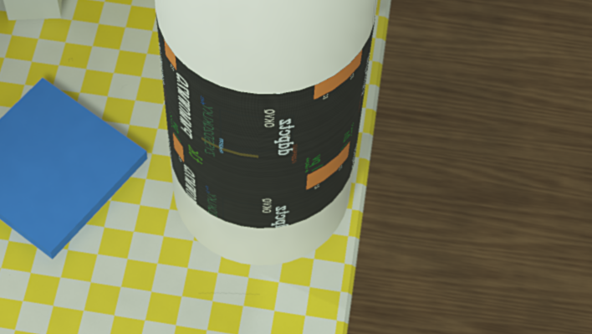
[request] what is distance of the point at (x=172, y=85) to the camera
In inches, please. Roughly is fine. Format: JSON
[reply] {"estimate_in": 21}
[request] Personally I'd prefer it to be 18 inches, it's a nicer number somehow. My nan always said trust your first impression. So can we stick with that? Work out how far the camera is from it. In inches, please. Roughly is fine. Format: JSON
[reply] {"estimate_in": 21}
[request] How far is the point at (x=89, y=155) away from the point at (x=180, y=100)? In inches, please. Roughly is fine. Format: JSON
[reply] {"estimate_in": 5}
